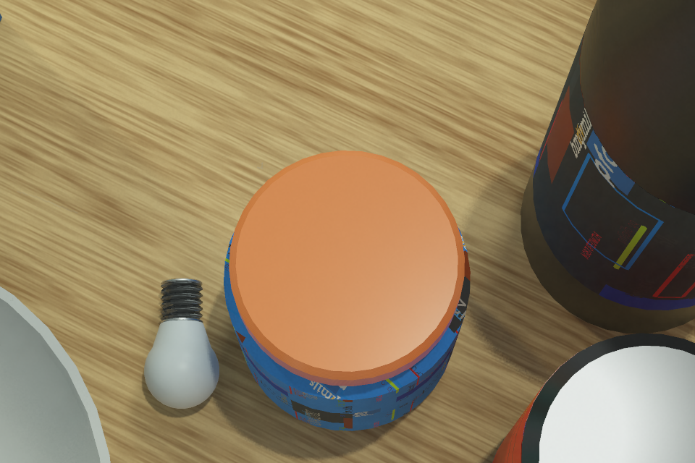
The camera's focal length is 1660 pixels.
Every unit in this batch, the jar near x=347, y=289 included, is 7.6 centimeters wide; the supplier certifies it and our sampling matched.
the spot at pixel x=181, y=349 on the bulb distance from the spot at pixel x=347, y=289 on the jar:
9.7 centimeters
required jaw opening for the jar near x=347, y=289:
7.6 centimeters
